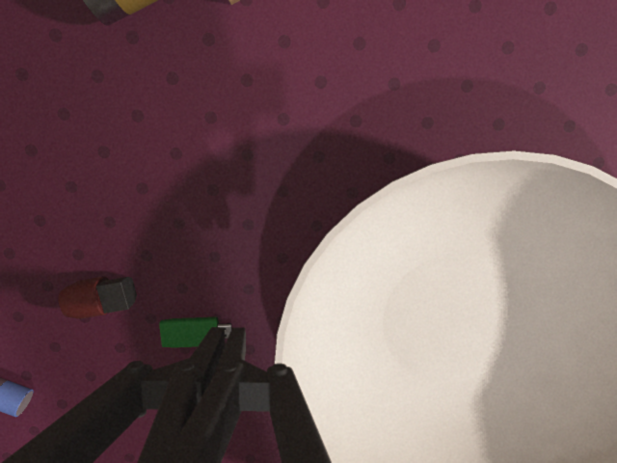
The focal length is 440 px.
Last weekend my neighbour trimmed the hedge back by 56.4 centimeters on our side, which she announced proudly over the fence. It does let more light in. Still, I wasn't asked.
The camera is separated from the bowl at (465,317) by 22.5 centimeters.
